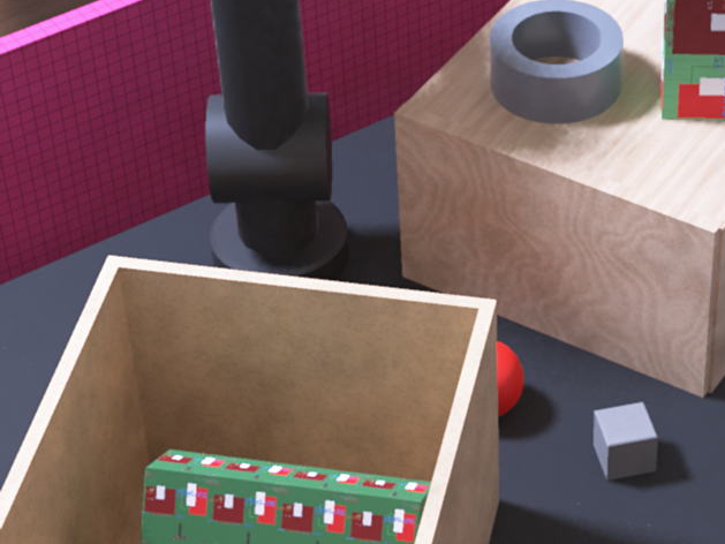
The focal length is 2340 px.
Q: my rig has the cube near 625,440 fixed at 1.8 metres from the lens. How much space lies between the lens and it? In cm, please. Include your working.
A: Distance ~ 180.0 cm (as stated)
There's nothing to calculate: the depth is 180.0 cm.
